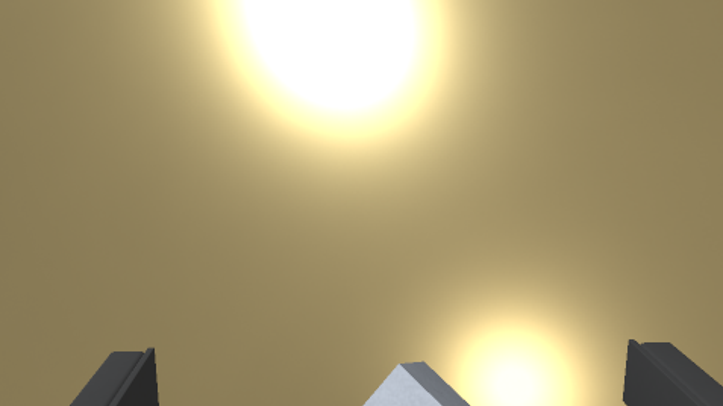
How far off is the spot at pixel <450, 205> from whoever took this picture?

About 5.9 inches

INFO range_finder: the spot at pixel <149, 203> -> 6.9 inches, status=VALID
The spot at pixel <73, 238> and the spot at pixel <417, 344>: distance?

About 4.3 inches

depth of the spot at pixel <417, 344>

About 5.7 inches

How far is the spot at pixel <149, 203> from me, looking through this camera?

6.9 inches

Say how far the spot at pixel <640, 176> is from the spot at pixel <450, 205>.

About 1.7 inches

